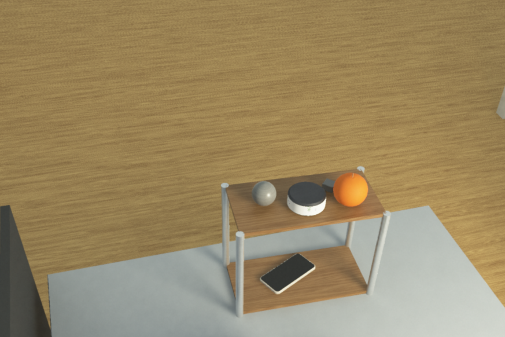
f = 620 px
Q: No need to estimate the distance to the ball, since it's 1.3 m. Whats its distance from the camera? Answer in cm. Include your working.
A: Depth = 130.0 cm (as stated)
No estimate is needed, so the answer is 130.0 cm.
